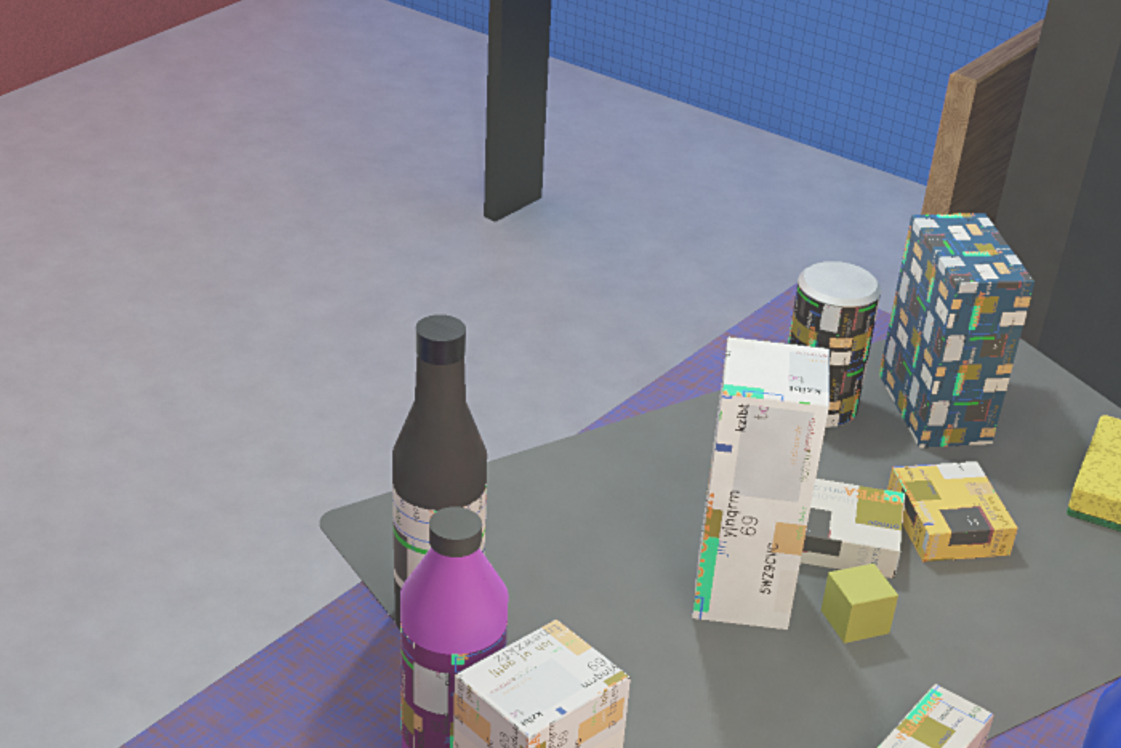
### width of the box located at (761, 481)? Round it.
approximately 7 centimeters

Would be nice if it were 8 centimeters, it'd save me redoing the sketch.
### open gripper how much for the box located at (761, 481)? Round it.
approximately 7 centimeters

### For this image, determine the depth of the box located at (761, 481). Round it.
approximately 110 centimeters

